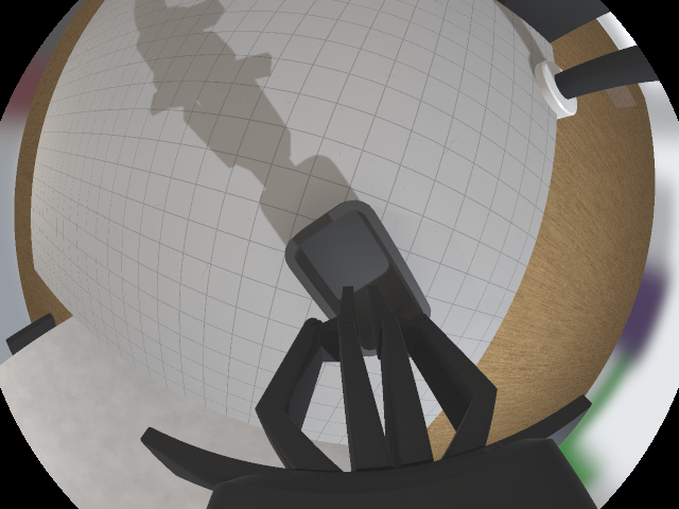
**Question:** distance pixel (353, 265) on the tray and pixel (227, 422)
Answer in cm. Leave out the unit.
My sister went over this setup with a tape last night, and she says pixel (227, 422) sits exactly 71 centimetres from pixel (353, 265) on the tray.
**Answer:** 71

